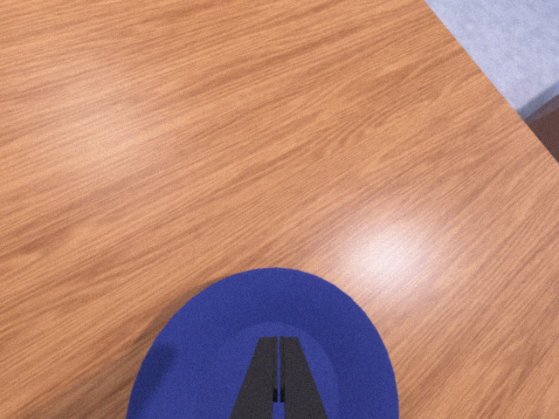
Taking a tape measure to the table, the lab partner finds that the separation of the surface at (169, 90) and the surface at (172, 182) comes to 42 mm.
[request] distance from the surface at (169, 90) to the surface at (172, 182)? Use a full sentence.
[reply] The vector from the surface at (169, 90) to the surface at (172, 182) has a length of 42 mm.
